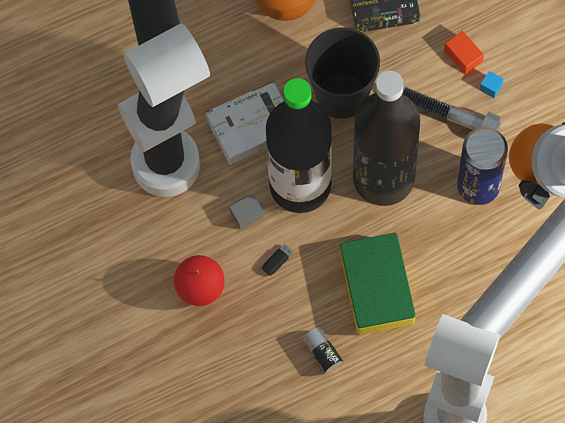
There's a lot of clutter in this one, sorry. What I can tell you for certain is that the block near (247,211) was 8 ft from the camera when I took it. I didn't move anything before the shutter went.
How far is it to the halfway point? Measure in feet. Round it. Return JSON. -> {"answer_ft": 4}
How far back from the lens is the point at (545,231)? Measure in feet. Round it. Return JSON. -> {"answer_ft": 7}
